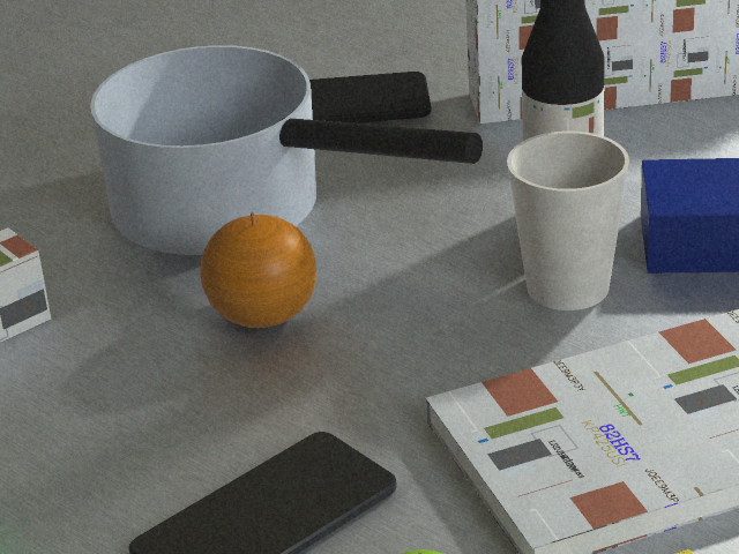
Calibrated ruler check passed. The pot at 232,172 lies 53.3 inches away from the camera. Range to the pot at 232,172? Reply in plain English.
Depth: 53.3 inches.
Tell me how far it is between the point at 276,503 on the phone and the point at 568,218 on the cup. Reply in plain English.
11.4 inches
